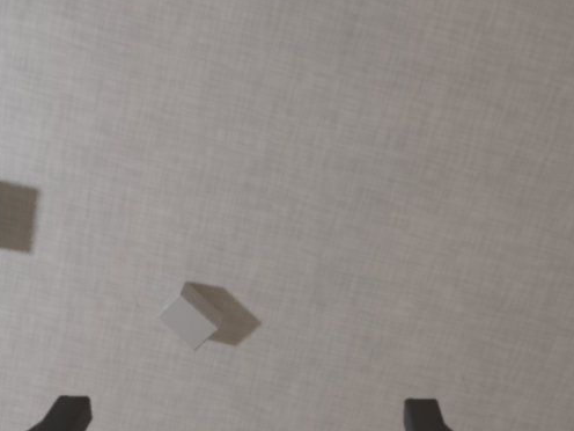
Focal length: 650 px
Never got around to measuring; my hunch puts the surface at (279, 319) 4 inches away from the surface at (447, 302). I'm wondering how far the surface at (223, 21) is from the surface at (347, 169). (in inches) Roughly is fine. 6 inches
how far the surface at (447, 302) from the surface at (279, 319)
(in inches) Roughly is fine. 5 inches
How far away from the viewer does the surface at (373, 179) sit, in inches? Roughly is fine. 19 inches
